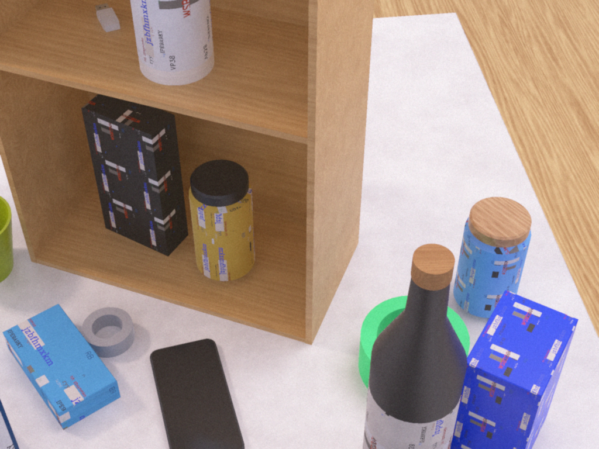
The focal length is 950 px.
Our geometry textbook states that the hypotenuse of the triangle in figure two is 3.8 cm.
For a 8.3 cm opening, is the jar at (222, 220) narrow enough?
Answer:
yes
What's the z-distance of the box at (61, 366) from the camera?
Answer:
94.1 cm
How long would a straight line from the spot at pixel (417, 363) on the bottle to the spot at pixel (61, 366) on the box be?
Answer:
39.5 cm
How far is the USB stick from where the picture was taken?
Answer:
91.6 cm
